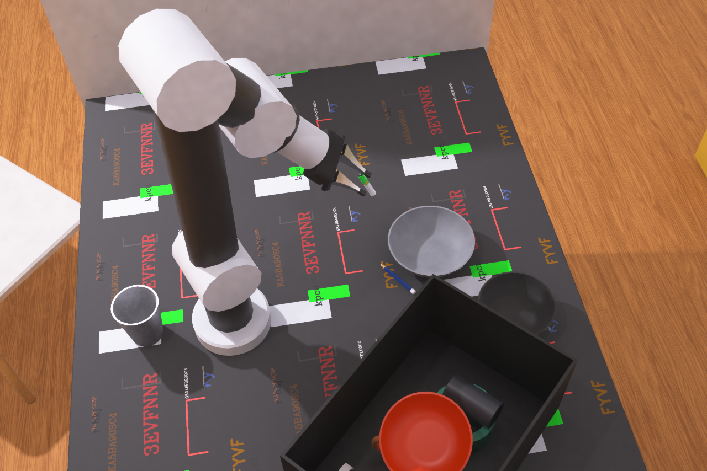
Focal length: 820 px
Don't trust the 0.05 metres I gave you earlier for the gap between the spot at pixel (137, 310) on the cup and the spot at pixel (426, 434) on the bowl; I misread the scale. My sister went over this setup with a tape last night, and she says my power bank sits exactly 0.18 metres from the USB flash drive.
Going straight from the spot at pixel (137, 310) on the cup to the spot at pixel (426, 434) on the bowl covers 0.56 metres.
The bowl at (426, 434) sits 1.23 metres from the camera.
